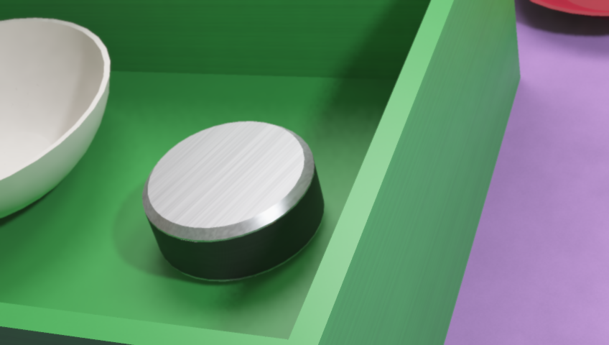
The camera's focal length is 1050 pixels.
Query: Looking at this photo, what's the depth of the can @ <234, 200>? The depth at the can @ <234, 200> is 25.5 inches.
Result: 25.5 inches, as you mentioned.
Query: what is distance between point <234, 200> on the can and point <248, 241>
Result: It comes to 1.1 inches.
